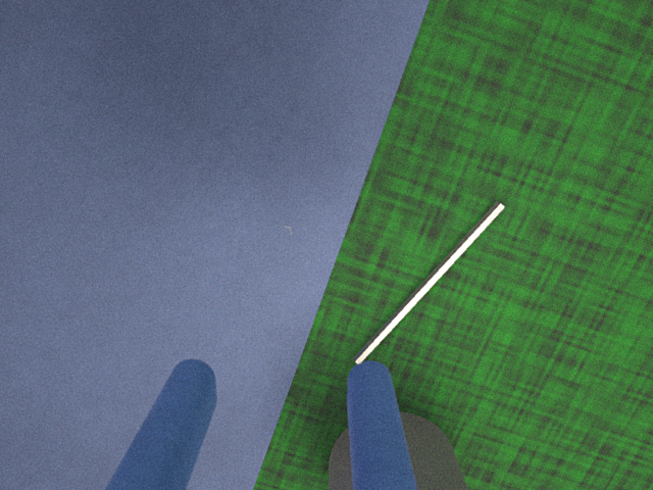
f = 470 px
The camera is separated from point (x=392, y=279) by 15.9 centimeters.
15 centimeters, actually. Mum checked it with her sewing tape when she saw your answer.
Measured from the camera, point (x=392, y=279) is 15 centimeters away.
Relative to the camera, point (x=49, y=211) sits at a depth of 14.6 centimeters.
